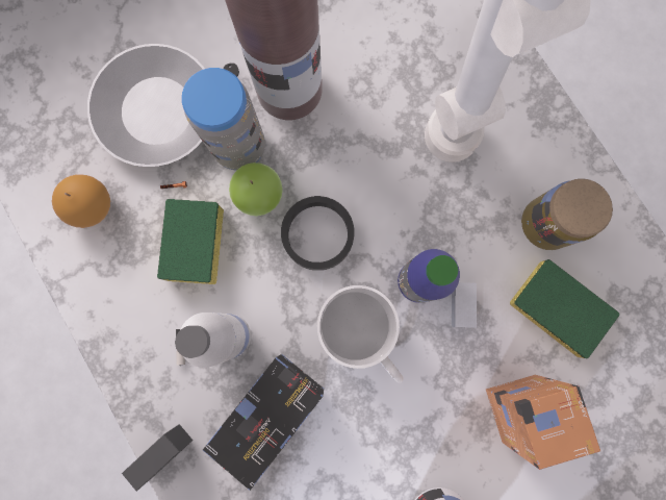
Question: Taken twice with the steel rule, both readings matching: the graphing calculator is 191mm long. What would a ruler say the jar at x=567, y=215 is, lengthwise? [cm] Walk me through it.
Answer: Distance ~ 62.7 cm
Endpoints: (526, 235), (607, 194)
Apparent span = sqrt((607 - 526)**2 + (235 - 194)**2) = 91 px
Focal length ~ 530 px
Actual span = distance * apparent span / focal length = 62.7 * 91 / 530 = 10.8 cm
